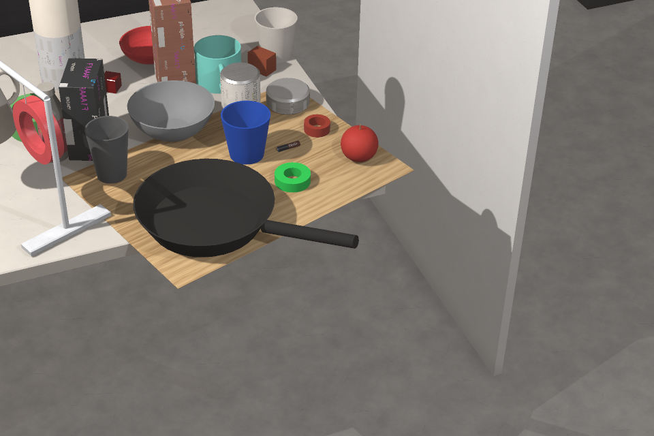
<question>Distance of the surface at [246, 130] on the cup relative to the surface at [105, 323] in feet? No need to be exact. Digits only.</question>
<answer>3</answer>
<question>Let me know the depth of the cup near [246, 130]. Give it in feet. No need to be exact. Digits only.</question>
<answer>7</answer>
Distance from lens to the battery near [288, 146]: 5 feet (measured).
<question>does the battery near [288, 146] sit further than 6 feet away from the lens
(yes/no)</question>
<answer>No.</answer>
